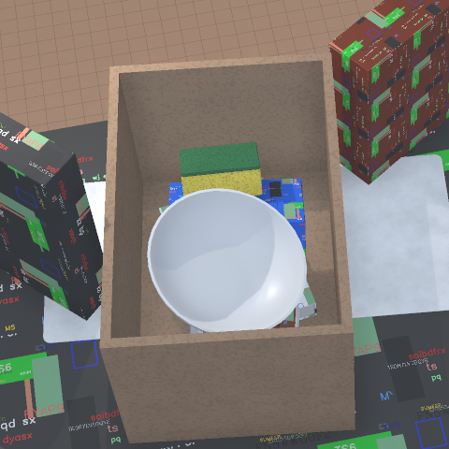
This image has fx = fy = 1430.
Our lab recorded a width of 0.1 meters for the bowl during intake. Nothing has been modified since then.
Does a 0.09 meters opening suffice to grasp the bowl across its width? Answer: Nope.
